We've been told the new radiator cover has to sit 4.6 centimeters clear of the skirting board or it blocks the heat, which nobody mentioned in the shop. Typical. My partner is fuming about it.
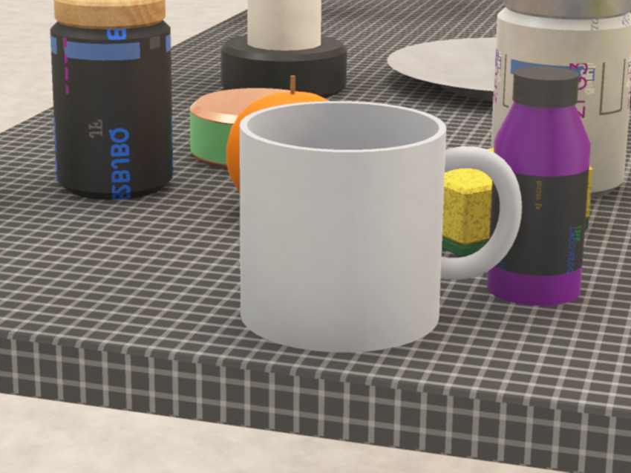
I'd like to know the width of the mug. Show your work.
Depth ≈ 66.0 cm
Edges: (240, 226), (518, 226)
Size in the image = 518 - 240 = 278 px
Focal length ≈ 1480 px
Real size = depth * size in the image / focal length = 66.0 * 278 / 1480 = 12.4 cm
